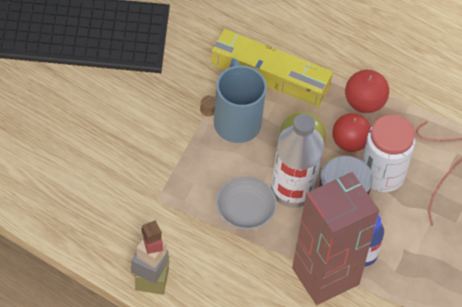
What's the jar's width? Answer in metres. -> 0.06 m.
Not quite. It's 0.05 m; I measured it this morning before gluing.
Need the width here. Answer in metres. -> 0.05 m.
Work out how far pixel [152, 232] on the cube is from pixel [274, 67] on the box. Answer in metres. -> 0.33 m.
